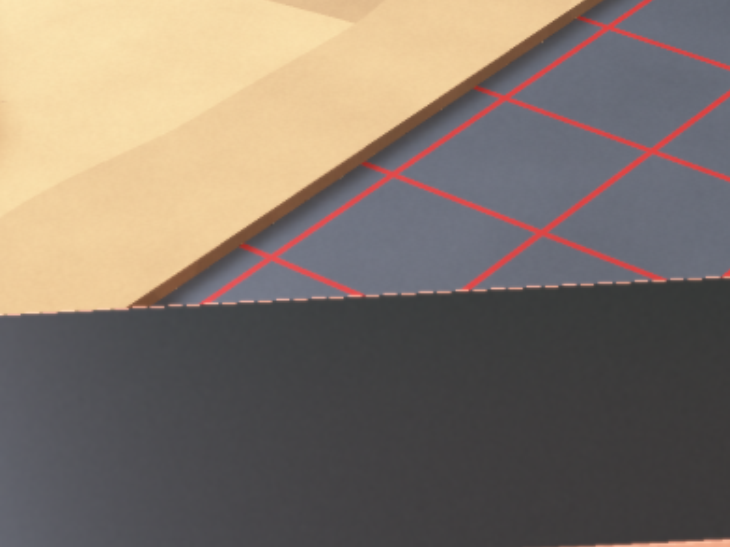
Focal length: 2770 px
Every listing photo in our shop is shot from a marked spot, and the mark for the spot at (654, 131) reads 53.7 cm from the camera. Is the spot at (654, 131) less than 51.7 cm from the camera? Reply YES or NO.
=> NO
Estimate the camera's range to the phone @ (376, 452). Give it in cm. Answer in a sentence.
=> It's 43.7 cm away.
